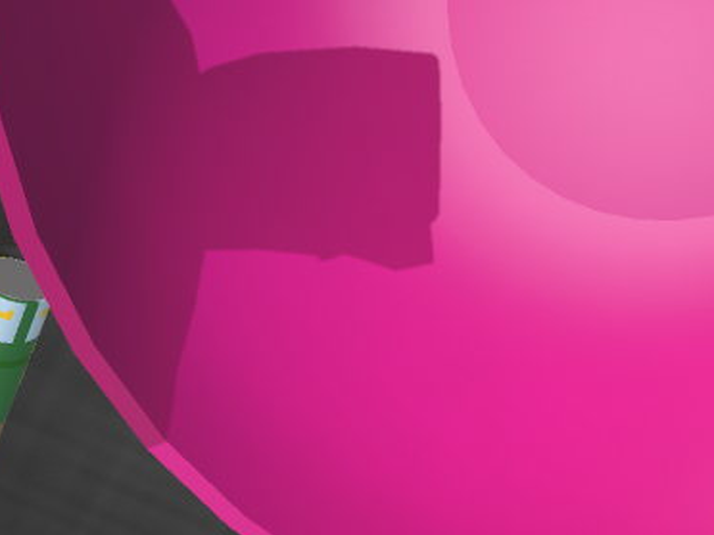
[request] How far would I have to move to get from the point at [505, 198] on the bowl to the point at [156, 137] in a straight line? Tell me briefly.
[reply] Around 6.2 centimeters, point to point.
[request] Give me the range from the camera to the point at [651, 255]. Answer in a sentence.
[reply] The camera is 16.7 centimeters from the point at [651, 255].
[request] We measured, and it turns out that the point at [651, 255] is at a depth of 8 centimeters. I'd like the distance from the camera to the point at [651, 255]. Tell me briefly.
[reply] 8 centimeters from the camera.
